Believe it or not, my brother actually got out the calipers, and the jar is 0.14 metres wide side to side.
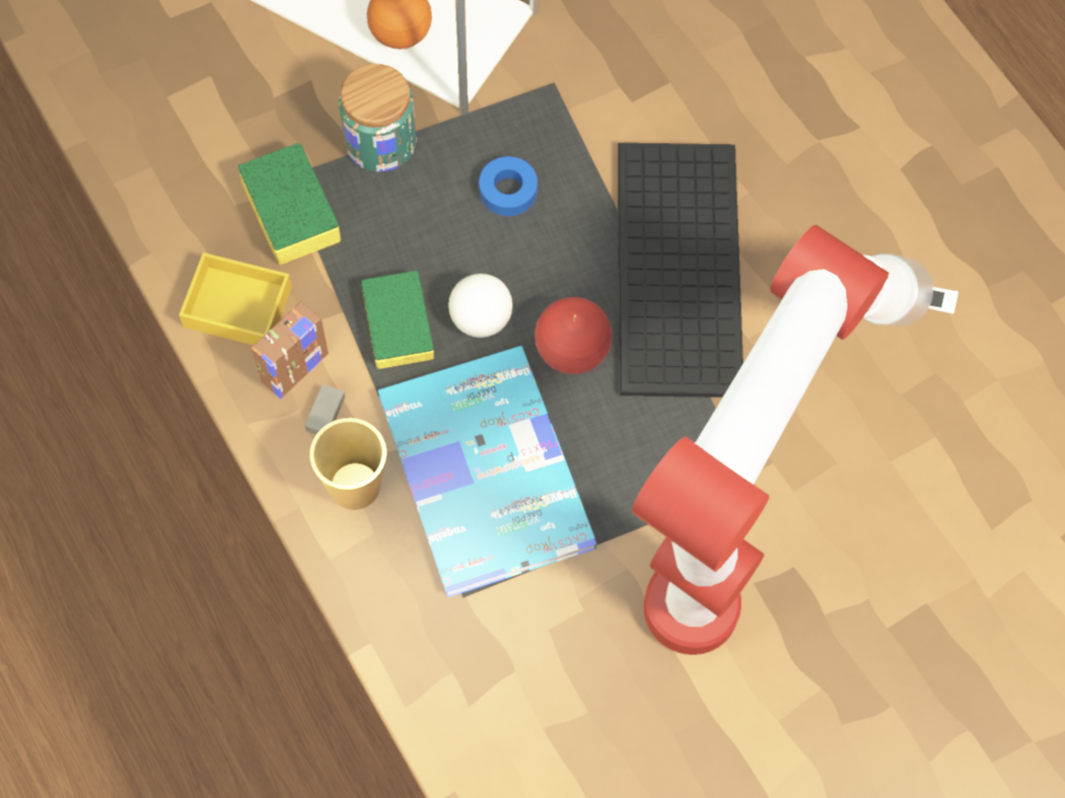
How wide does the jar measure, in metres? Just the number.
0.14
